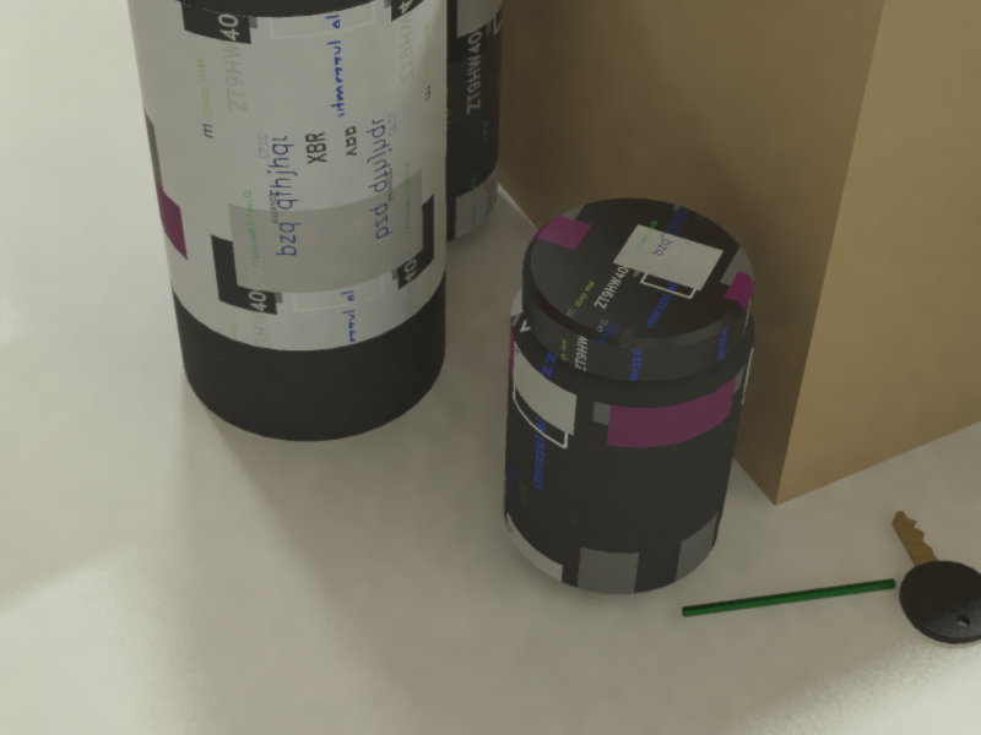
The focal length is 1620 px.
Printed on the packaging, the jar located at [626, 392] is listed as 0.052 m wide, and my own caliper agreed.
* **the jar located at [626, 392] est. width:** 0.052 m.
